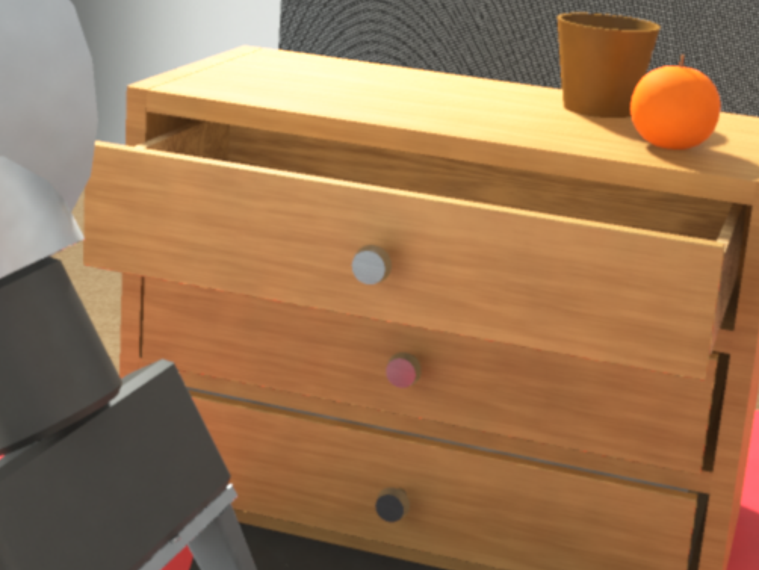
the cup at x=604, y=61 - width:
71 millimetres.
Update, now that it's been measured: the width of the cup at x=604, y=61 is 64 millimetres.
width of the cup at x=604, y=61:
64 millimetres.
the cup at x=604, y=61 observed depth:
1080 millimetres.
